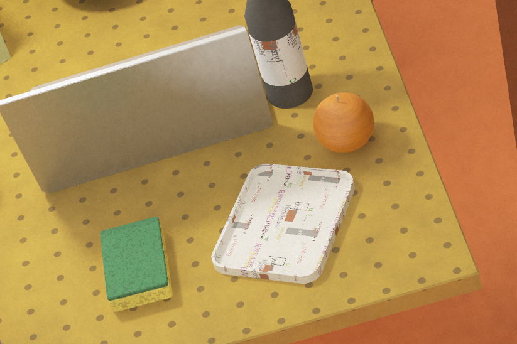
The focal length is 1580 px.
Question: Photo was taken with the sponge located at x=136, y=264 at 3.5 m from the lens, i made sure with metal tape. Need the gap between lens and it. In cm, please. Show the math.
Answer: Distance = 350.0 cm (your figure)
No estimate is needed, so the answer is 350.0 cm.
